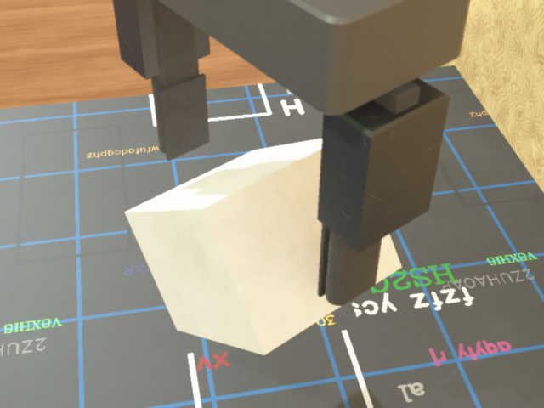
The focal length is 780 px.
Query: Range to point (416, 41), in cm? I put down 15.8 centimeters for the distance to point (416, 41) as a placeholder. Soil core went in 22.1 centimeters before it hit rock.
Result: I'd say 19.8 cm.
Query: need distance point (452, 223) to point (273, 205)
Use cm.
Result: Straight line: 19.7 cm.
